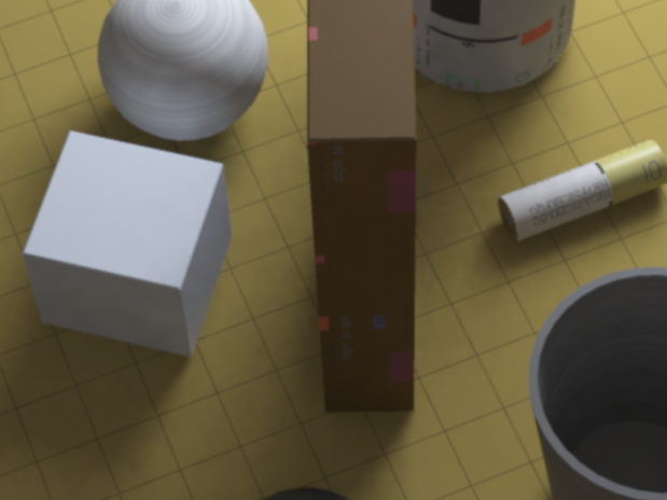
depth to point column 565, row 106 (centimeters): 93
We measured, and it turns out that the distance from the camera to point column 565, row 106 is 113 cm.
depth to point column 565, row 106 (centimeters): 113
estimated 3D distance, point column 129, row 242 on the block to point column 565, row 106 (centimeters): 24
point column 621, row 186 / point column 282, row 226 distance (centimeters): 16
